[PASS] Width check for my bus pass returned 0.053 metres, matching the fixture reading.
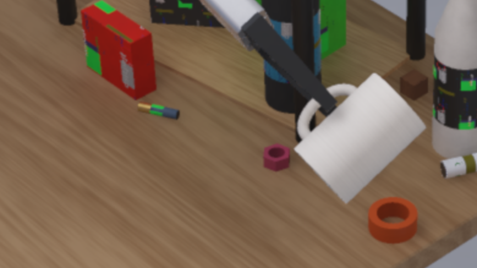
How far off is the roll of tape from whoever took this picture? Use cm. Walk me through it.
Actual size ~ 4.6 cm
Edges: (368, 220), (416, 220)
Apparent size = 416 - 368 = 48 px
Focal length ~ 1880 px
Depth = focal length * actual size / apparent size = 1880 * 4.6 / 48 = 180.2 cm
